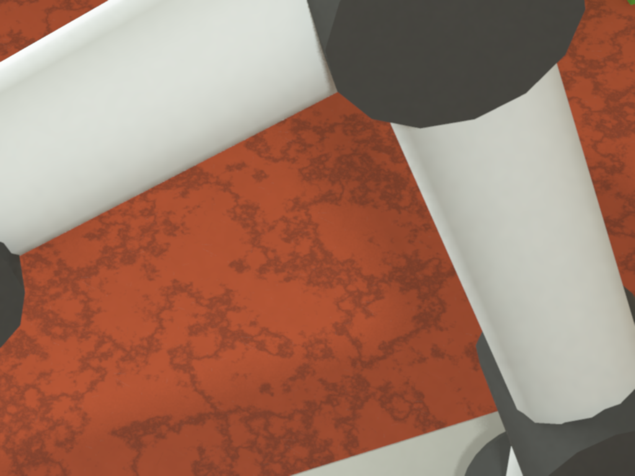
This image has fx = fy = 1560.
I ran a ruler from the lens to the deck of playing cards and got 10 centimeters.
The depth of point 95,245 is 192 centimeters.
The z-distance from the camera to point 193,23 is 56 centimeters.
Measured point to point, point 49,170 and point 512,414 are 33 centimeters apart.
